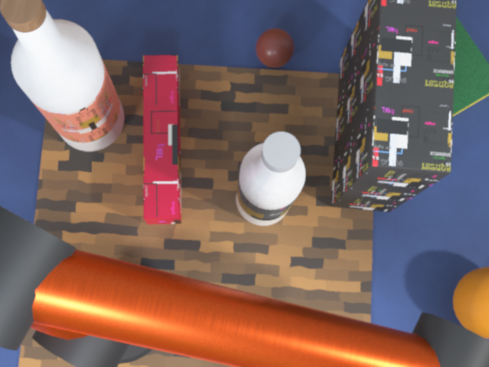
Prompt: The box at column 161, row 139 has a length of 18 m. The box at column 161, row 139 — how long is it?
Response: 18 m can't be right. It looks like about 18.1 centimeters.

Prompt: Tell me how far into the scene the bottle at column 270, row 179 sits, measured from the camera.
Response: 62.5 centimeters

